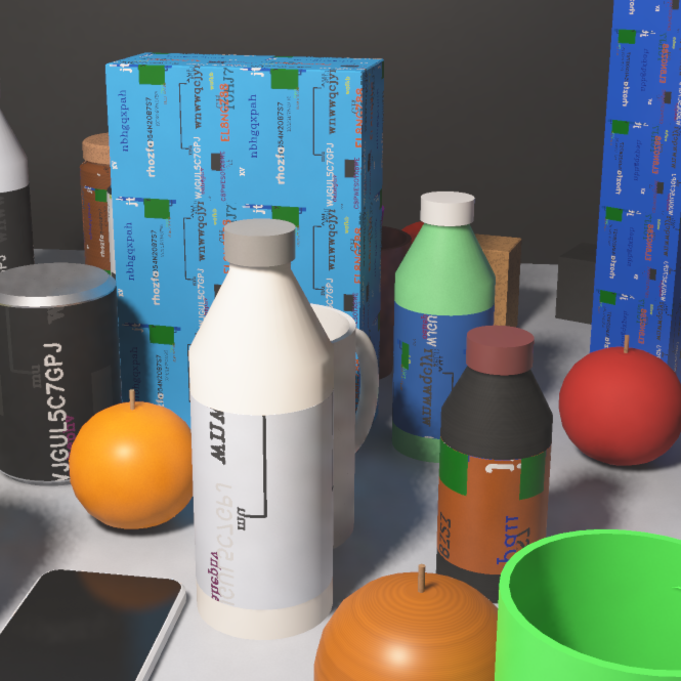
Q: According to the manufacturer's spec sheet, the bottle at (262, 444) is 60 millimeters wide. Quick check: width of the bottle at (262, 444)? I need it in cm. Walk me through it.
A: True size = 6.0 cm (as stated)
Answer: 6.0 cm
